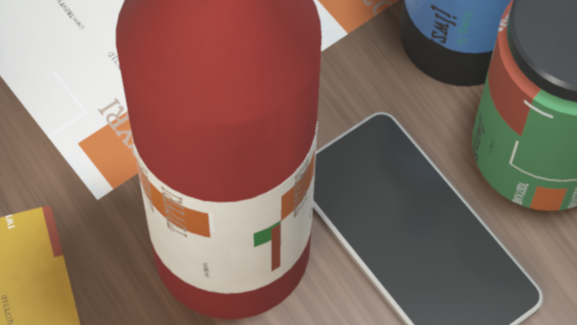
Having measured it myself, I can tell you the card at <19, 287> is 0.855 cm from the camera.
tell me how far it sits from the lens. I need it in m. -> That 0.855 cm doesn't fit this picture. I'd estimate 0.855 metres.
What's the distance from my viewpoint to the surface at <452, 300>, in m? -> 0.846 metres
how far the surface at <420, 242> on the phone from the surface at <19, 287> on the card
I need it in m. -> 0.223 metres
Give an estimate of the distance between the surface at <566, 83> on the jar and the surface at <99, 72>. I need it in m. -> 0.297 metres
